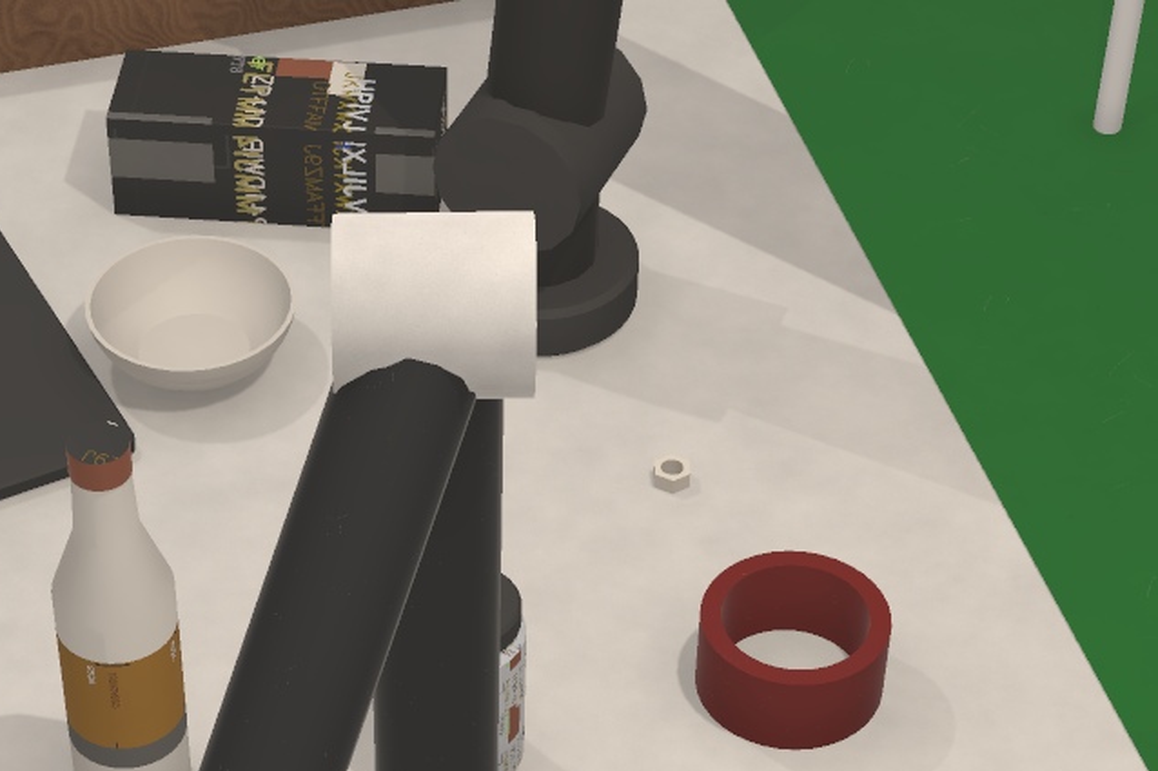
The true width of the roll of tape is 0.09 metres.
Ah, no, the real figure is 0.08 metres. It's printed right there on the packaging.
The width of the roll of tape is 0.08 metres.
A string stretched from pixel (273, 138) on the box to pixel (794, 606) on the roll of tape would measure 0.38 metres.
